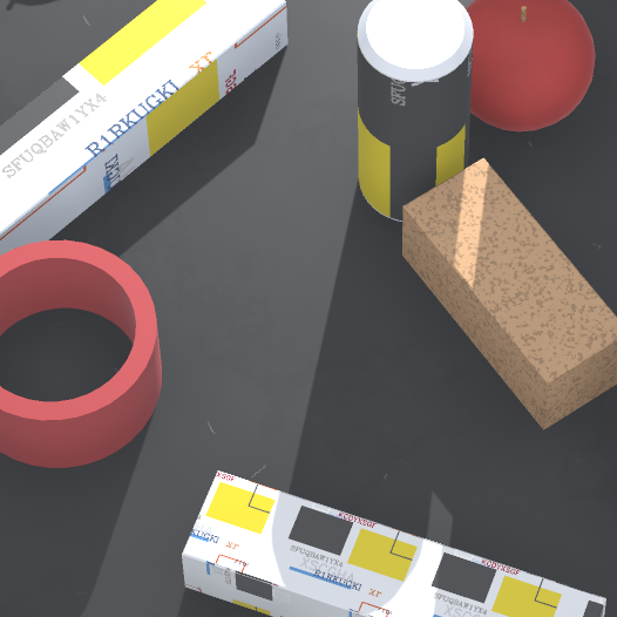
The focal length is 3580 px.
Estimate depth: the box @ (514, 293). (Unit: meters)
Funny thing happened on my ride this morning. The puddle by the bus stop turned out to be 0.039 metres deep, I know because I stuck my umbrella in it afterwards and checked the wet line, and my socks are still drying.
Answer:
I'd say 1.66 metres.
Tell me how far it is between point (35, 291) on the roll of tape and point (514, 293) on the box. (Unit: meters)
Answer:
It's about 0.23 metres.
